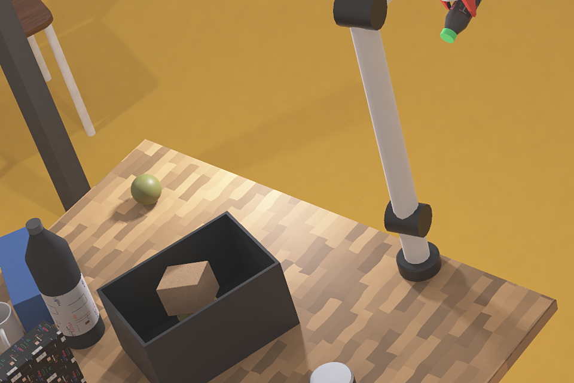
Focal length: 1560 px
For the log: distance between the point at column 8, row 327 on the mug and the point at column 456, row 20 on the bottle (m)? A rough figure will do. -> approx 1.1 m
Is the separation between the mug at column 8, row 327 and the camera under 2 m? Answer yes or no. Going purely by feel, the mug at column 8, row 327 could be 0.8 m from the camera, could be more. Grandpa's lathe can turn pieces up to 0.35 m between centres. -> No
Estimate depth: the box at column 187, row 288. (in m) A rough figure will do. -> About 2.9 m.
